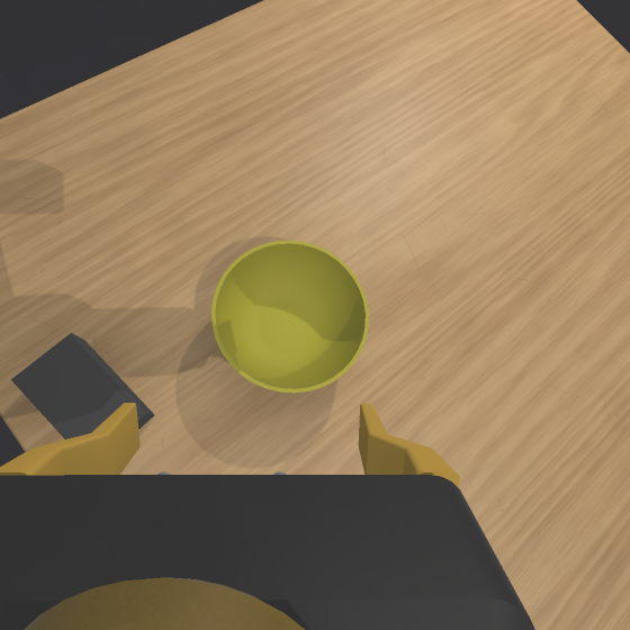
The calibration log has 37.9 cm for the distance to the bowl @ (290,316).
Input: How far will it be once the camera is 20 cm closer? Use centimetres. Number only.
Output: 17.9
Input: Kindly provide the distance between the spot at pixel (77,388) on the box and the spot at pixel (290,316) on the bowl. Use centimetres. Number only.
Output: 17.6
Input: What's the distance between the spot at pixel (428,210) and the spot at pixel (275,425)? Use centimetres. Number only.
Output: 26.4
